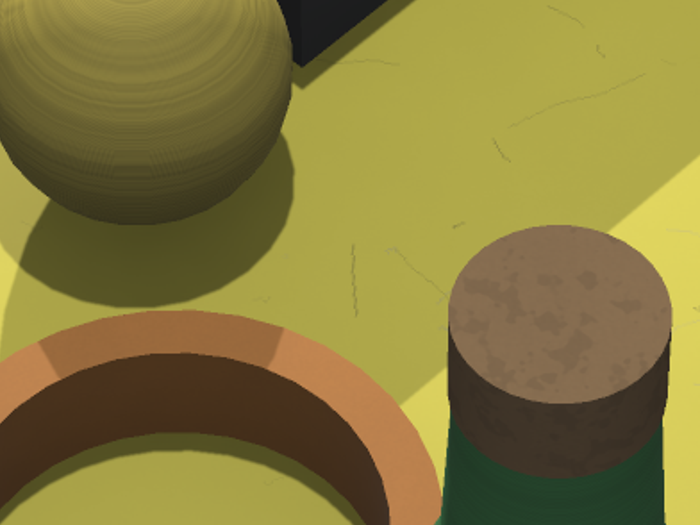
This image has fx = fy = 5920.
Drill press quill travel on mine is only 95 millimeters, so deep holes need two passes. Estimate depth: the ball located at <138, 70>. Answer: 1051 millimeters
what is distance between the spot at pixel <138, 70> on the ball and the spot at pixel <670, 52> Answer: 119 millimeters
